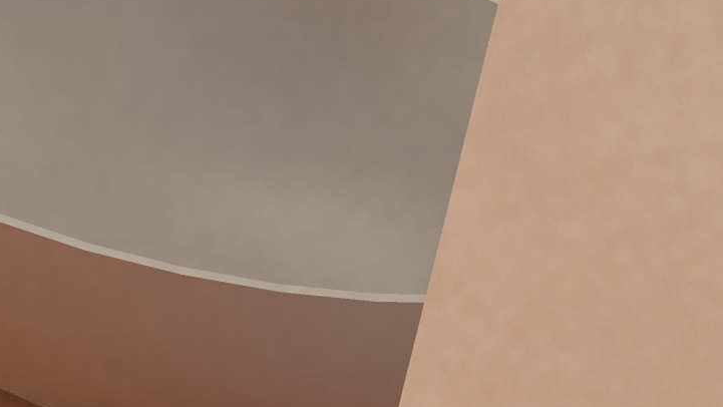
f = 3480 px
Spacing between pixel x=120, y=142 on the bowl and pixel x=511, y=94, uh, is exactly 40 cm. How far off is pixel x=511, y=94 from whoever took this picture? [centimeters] 57.5
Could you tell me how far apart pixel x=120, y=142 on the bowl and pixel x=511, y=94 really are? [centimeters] 40
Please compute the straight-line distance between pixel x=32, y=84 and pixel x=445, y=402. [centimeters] 38.6
